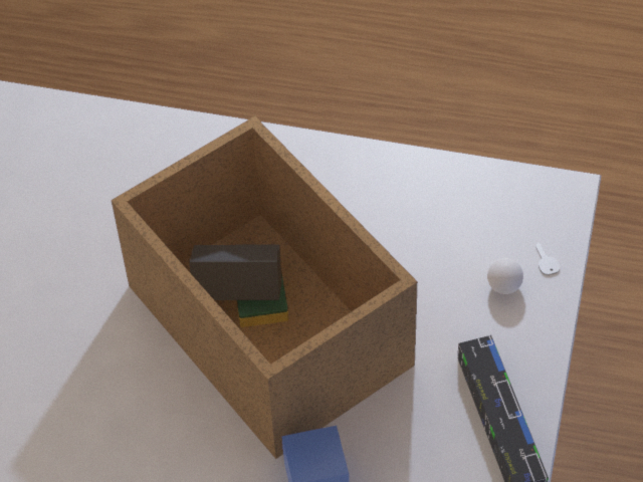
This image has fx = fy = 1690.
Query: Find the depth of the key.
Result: Roughly 2.04m from the viewpoint.
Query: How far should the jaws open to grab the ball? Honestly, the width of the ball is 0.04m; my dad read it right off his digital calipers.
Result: It's 0.04m, as stated.
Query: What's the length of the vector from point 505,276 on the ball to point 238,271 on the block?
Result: 0.3m
